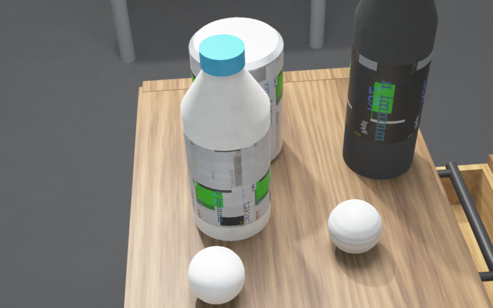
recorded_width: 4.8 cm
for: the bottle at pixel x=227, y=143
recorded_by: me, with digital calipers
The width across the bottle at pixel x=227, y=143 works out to 4.8 cm.
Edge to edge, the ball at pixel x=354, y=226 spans 3.1 cm.
